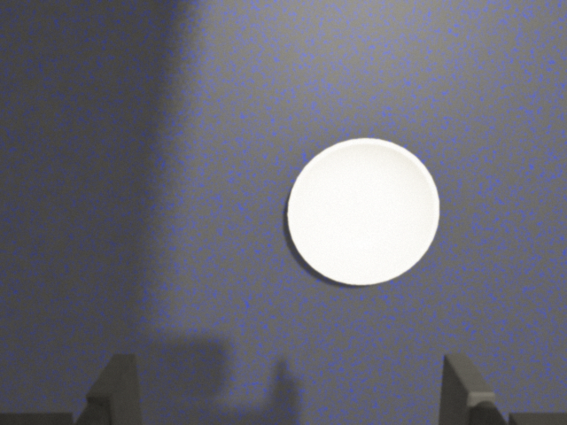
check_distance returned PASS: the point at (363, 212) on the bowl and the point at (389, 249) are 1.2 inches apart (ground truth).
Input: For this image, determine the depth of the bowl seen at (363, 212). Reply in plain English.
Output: 12.5 inches from the camera.
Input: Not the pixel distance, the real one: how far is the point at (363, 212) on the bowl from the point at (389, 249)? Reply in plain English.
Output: I get 1.2 inches.
